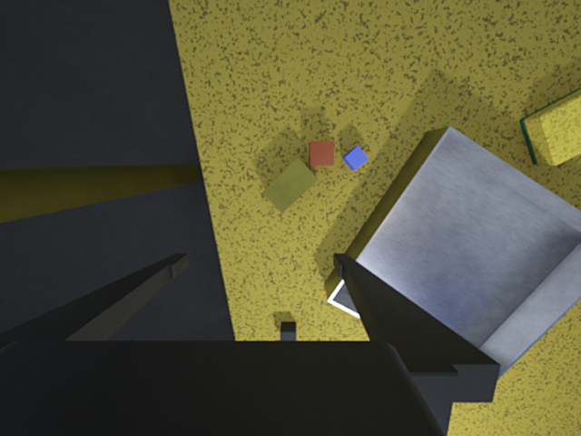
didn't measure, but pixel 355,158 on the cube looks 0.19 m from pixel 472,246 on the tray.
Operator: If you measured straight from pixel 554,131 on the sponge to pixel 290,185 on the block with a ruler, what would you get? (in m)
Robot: Around 0.325 m.
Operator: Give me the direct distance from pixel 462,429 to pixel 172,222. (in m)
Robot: Around 1.22 m.
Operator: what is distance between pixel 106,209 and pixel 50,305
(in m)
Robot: Around 0.709 m.
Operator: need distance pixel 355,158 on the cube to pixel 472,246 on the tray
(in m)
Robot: Around 0.227 m.
